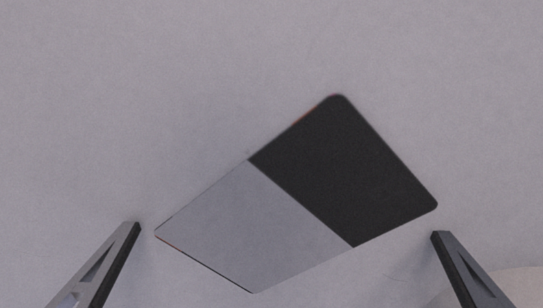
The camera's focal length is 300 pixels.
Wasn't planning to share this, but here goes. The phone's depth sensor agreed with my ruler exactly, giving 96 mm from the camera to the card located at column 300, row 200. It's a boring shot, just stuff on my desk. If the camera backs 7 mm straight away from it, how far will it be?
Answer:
103 mm.
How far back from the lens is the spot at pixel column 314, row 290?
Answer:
128 mm.
